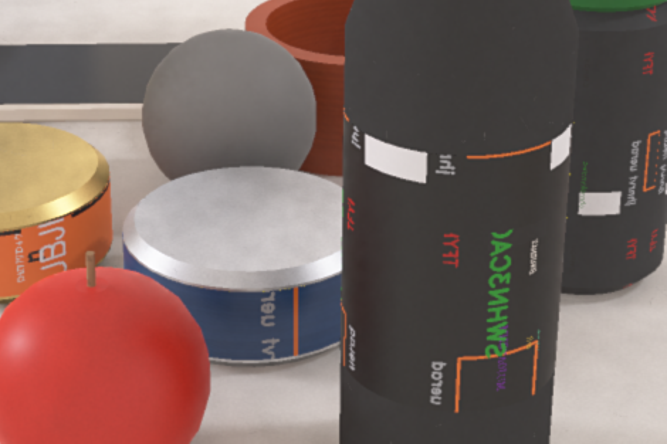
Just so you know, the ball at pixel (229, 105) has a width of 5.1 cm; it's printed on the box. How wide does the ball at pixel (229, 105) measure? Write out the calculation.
Physical size = 5.1 cm (from the question)
There's nothing to calculate: the width is 5.1 cm.
